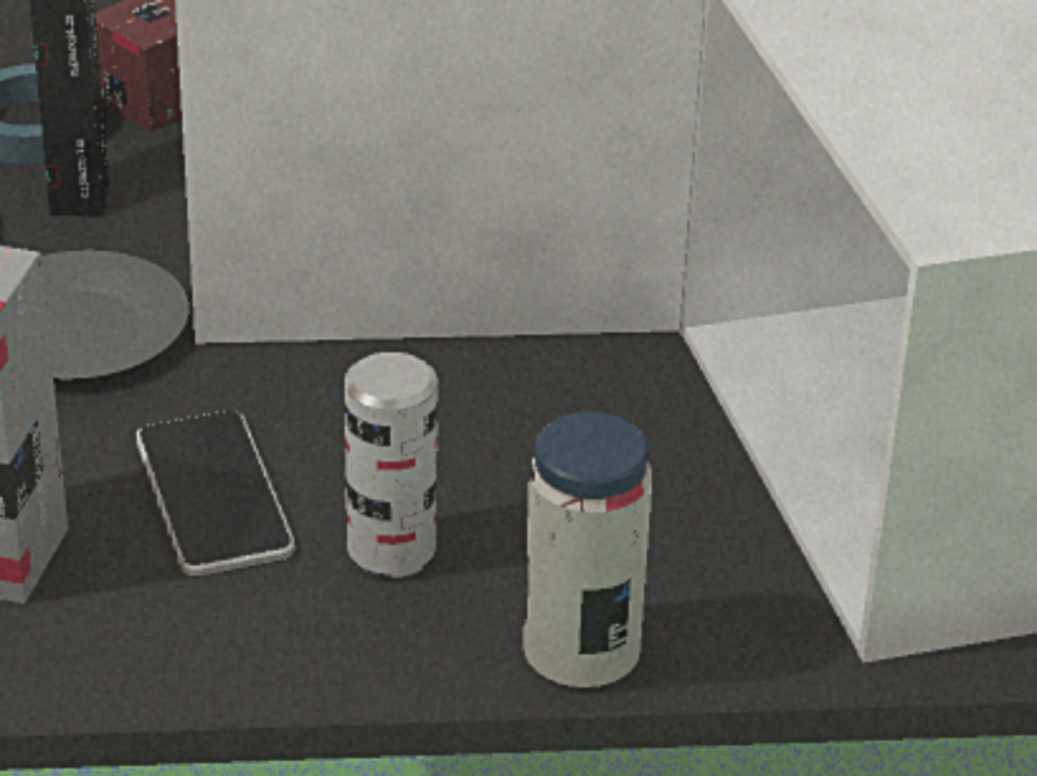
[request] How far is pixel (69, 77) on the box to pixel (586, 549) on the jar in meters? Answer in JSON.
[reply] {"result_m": 0.59}
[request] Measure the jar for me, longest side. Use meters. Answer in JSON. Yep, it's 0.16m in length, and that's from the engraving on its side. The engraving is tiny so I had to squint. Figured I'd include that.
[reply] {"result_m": 0.16}
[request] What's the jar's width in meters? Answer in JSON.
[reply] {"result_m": 0.06}
